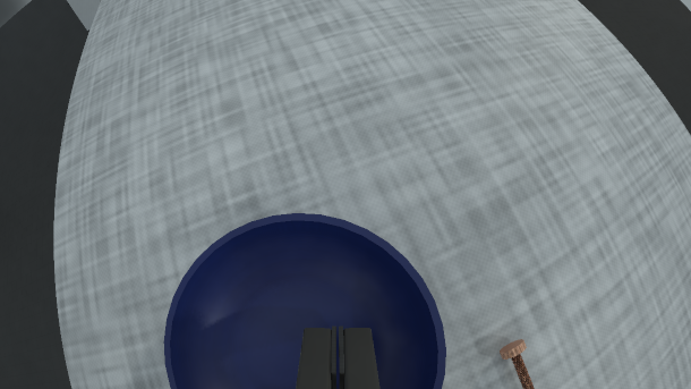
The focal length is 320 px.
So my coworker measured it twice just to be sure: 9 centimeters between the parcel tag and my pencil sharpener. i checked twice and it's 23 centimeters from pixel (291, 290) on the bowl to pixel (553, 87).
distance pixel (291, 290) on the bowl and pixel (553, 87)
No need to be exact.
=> That's given as 23 centimeters.
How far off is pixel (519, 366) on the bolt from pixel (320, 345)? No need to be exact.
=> It comes to 10 centimeters.
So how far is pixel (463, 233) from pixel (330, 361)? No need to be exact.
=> I get 10 centimeters.
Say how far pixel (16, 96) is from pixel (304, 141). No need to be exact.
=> Straight line: 290 centimeters.
